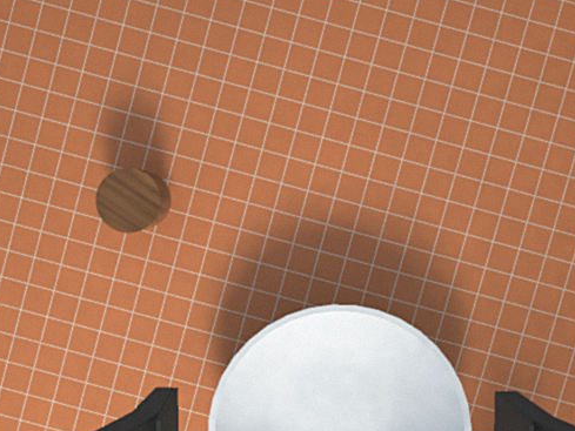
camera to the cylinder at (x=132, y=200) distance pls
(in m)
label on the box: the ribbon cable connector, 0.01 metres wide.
0.257

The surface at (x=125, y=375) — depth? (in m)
0.287

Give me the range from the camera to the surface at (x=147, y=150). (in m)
0.283

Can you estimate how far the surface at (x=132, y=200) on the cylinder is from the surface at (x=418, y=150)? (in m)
0.139

